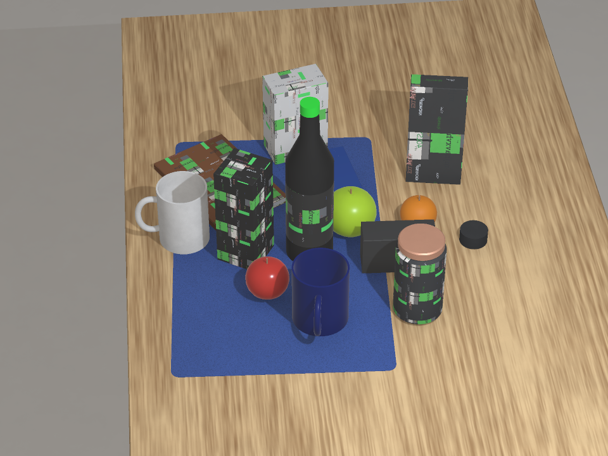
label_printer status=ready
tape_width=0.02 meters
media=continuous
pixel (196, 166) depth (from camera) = 2.92 meters
